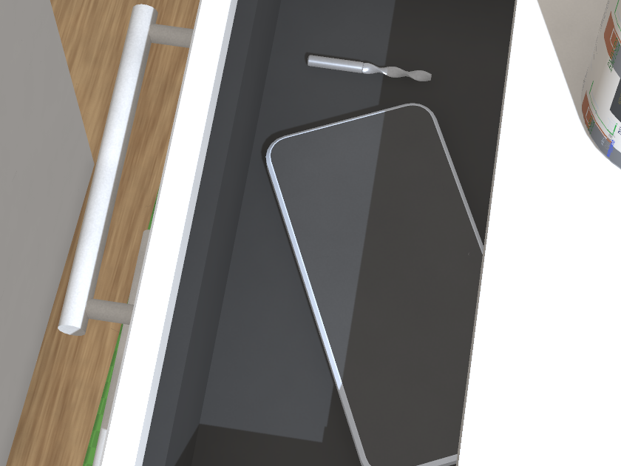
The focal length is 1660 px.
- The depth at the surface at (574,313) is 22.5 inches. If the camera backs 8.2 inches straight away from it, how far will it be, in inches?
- 30.7 inches
